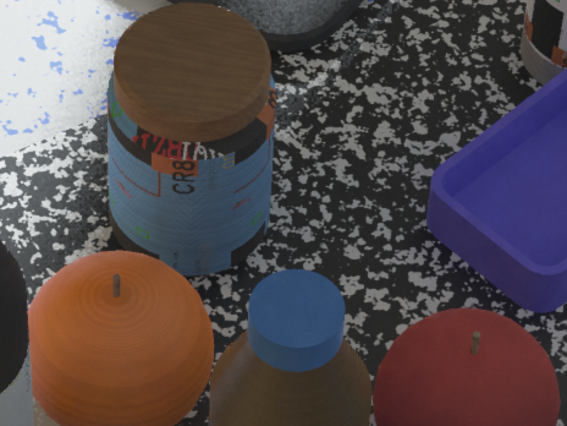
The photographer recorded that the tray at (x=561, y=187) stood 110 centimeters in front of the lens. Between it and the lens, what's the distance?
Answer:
From what you told me, 110 centimeters.
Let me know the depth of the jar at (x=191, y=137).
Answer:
Depth: 100.4 centimeters.
